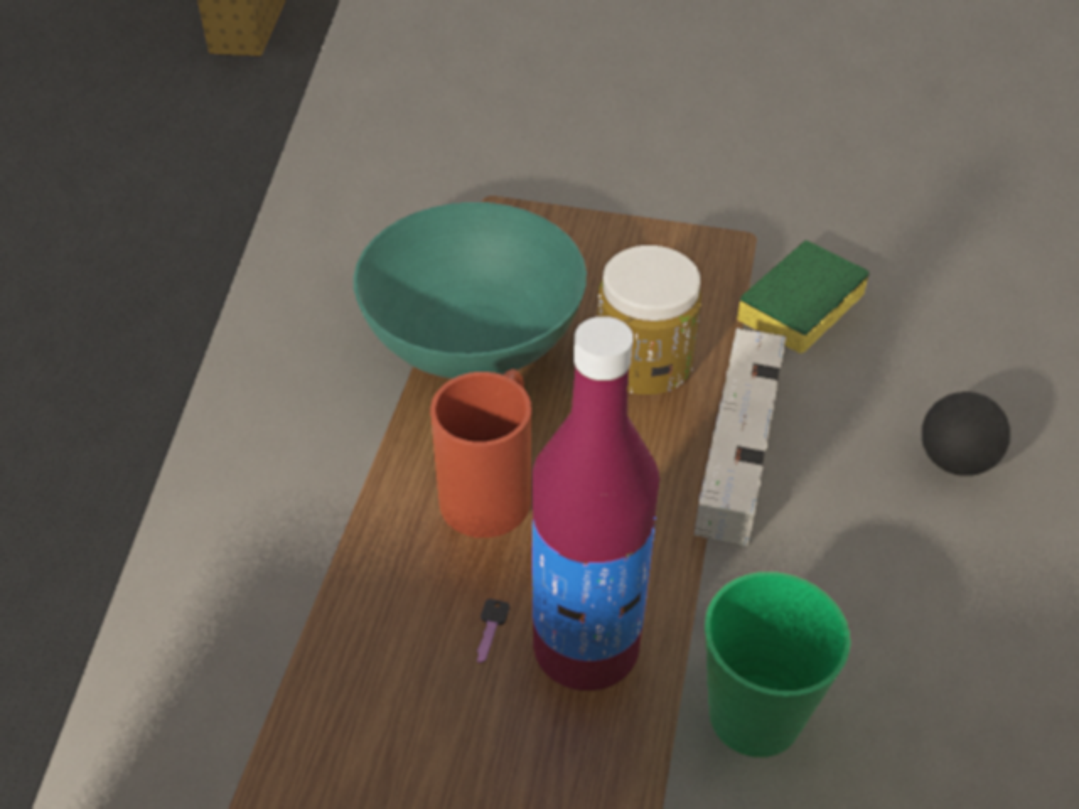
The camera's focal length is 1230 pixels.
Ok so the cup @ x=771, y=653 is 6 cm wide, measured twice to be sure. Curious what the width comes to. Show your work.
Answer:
Real size = 6.0 cm (from the question)
Answer: 6.0 cm
